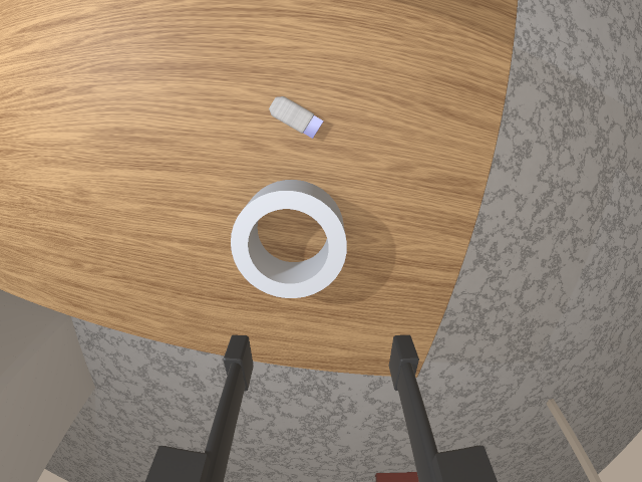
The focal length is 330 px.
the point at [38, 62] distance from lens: 26 cm
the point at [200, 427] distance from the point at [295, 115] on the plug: 204 cm
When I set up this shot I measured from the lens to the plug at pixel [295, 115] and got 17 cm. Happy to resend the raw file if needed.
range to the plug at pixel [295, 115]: 17 cm
